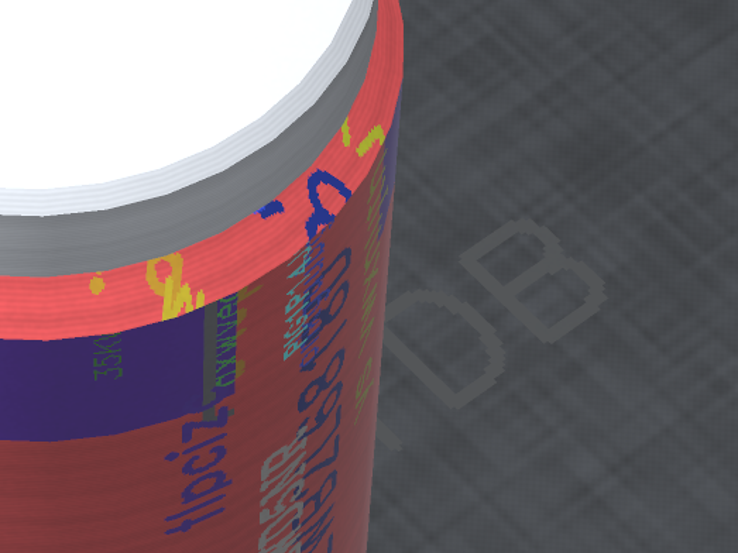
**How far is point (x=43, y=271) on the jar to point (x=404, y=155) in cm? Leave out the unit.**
19

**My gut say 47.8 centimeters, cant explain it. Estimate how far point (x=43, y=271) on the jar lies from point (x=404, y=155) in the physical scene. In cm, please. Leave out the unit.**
19

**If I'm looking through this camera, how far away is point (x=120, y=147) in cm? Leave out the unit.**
45.3

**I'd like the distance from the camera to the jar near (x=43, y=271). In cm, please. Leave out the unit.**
45.8

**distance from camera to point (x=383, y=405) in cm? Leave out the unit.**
61.7

